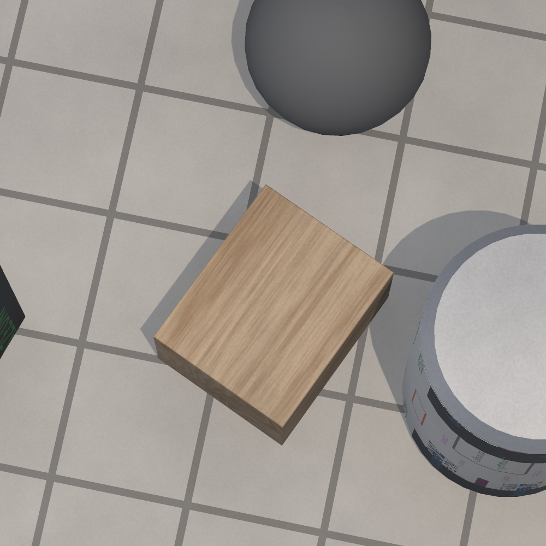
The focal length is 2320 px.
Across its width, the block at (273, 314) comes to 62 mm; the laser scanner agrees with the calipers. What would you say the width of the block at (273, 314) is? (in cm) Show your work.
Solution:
Real size = 6.2 cm (given)
No estimate is needed, so the answer is 6.2 cm.
